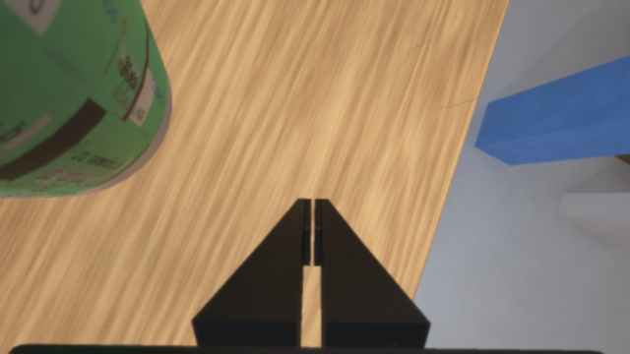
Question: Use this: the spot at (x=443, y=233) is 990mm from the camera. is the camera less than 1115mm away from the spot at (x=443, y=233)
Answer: yep

